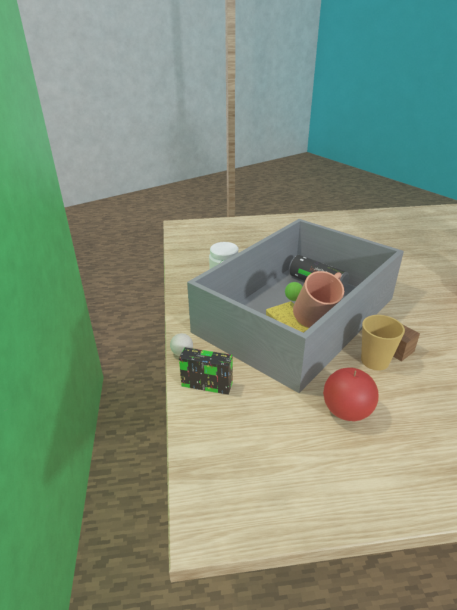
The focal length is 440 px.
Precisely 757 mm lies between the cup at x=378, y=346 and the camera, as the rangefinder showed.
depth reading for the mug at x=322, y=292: 860 mm
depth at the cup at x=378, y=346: 757 mm
